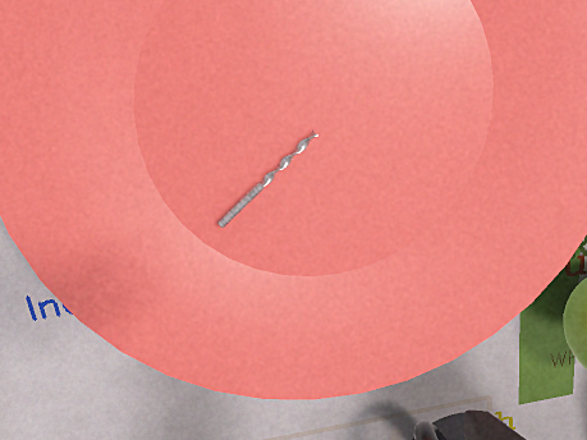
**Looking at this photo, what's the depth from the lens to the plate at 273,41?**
0.221 meters

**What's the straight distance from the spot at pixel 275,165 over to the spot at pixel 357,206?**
0.041 meters

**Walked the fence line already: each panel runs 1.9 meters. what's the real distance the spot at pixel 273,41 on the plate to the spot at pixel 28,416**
0.208 meters

